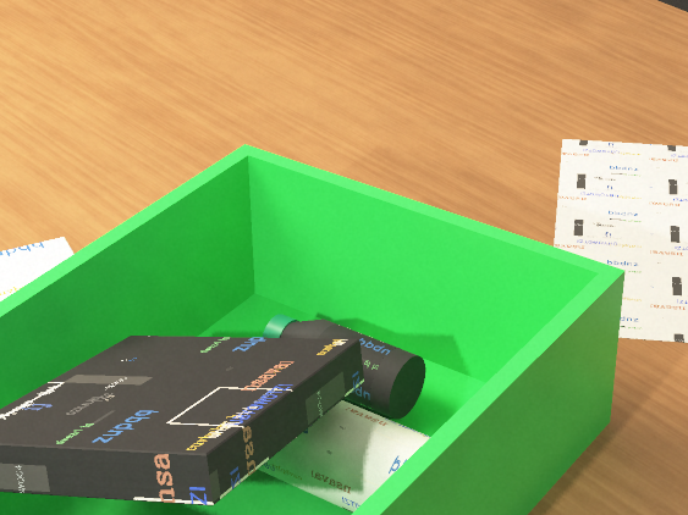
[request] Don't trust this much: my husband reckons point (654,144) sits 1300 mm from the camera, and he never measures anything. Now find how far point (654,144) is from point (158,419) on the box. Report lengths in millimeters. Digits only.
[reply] 671
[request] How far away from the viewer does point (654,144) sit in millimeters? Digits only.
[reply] 1384
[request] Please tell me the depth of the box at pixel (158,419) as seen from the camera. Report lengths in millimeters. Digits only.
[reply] 855
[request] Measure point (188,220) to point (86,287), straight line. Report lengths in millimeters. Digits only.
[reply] 103
